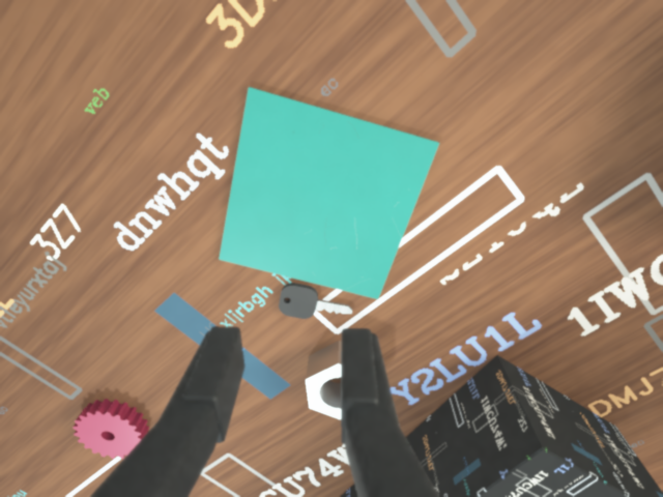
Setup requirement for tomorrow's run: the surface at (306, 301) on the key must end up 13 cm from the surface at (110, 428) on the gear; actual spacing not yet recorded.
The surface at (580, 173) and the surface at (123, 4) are 21.8 cm apart.
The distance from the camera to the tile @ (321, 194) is 20.3 cm.
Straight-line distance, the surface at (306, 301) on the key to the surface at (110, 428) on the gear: 16.4 cm.
